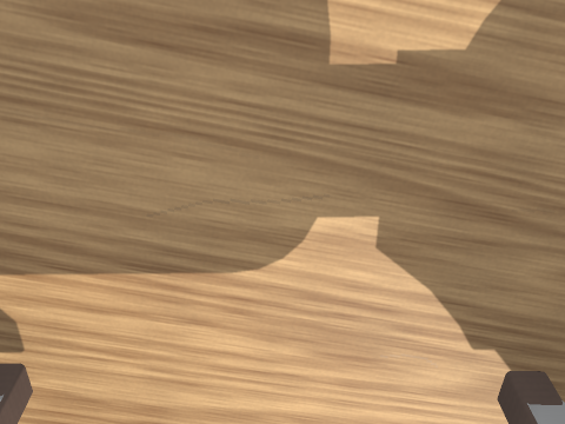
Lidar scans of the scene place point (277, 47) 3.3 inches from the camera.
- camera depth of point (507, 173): 3.8 inches
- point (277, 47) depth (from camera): 3.3 inches
